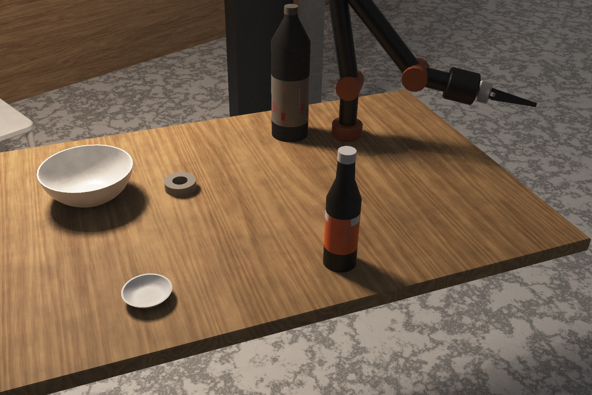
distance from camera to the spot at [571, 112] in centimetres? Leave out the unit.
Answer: 378
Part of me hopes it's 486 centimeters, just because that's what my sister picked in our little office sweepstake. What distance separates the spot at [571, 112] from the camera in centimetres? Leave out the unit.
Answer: 378
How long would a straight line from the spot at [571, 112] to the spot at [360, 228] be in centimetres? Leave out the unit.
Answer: 298
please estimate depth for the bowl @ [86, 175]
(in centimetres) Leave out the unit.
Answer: 137
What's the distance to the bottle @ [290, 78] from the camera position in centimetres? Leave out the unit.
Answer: 144
